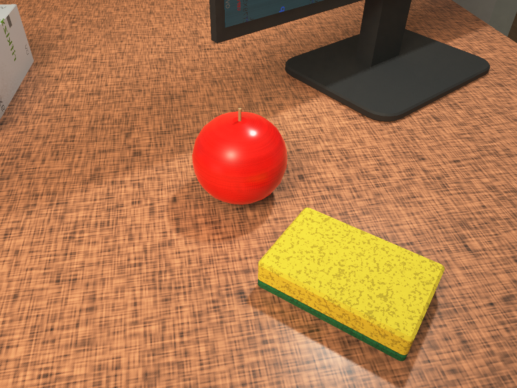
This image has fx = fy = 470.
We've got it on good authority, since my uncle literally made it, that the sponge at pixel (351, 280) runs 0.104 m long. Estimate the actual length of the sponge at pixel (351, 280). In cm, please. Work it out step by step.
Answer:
True size ≈ 10.4 cm (given)
No estimate is needed, so the answer is 10.4 cm.
